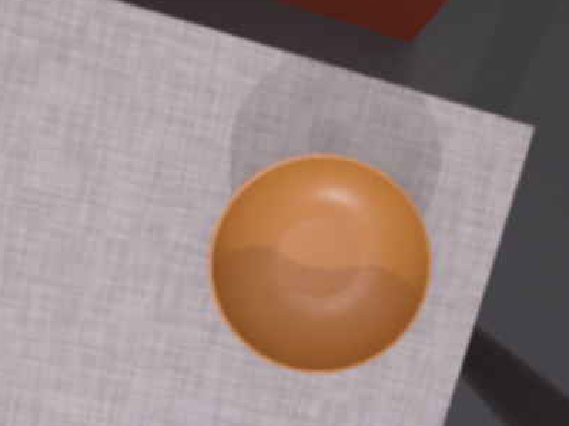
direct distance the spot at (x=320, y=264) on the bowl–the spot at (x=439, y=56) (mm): 1031
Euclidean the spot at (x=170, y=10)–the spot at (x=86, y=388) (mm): 1073
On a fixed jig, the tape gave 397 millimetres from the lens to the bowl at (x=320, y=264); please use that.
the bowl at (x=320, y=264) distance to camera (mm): 397
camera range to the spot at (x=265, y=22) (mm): 1232
